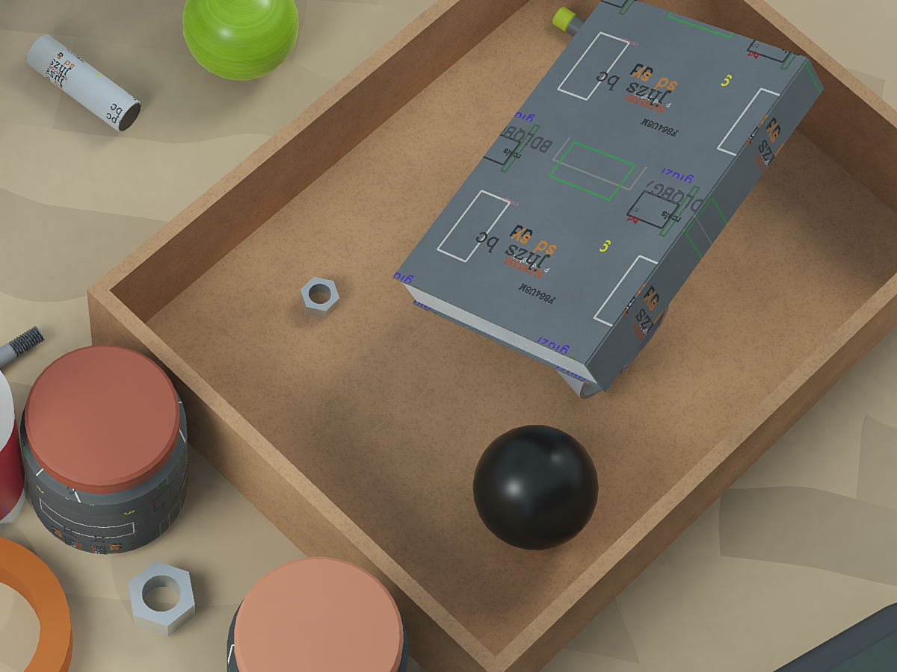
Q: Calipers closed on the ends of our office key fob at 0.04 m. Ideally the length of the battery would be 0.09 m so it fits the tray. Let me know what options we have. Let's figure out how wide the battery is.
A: Roughly 0.02 m.
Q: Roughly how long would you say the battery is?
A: Roughly 0.07 m.
